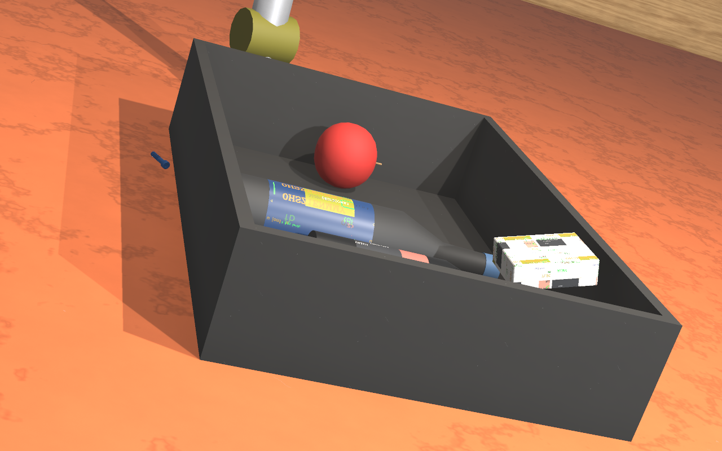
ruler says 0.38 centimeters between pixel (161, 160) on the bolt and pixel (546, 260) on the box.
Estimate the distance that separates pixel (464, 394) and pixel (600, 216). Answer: Around 80.1 centimeters
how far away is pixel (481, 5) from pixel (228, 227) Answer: Around 264.1 centimeters
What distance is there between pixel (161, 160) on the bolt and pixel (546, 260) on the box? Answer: I think there's been a mix-up: it looks like 48.3 centimeters, not 0.38 centimeters.
